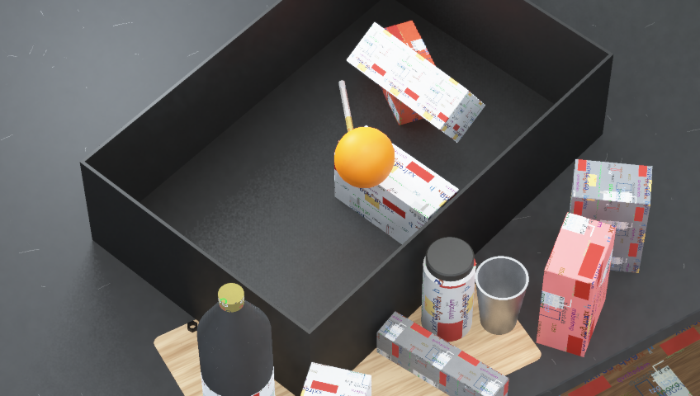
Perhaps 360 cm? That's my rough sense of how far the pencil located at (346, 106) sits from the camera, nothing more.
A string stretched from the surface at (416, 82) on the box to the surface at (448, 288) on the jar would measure 31 cm.
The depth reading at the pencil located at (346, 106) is 314 cm.
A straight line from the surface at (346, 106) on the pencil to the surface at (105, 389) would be 55 cm long.
